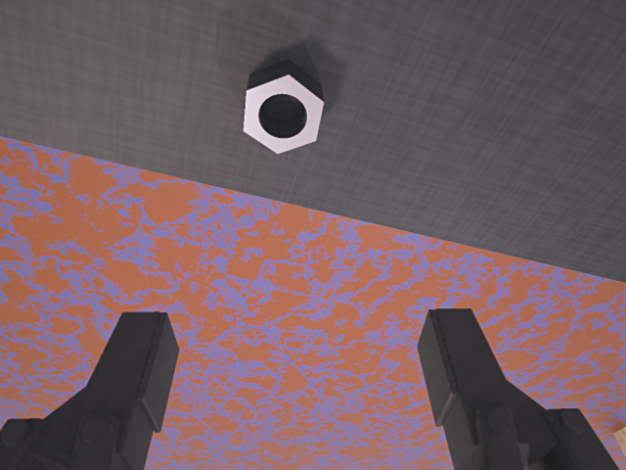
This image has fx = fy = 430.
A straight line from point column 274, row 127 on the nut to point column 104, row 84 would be 0.076 meters long.
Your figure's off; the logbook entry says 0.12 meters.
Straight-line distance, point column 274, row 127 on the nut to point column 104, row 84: 0.12 meters.
